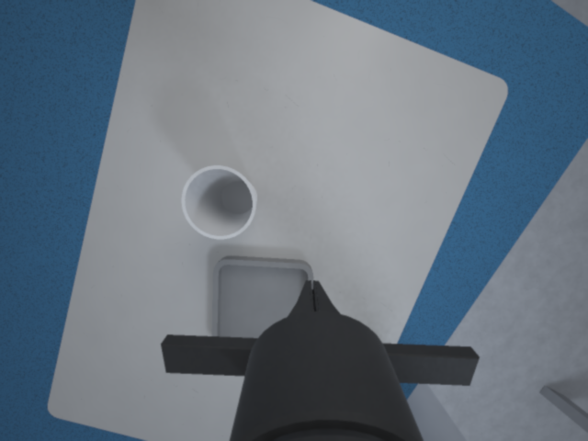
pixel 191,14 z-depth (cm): 26.2
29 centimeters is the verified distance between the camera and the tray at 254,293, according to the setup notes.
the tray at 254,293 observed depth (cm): 29
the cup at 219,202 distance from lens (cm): 26.2
